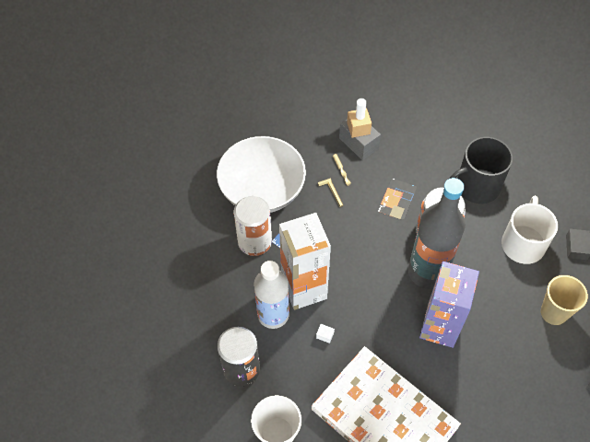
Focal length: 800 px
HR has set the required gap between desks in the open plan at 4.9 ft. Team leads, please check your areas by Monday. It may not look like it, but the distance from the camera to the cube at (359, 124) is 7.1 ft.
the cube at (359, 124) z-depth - 7.1 ft.
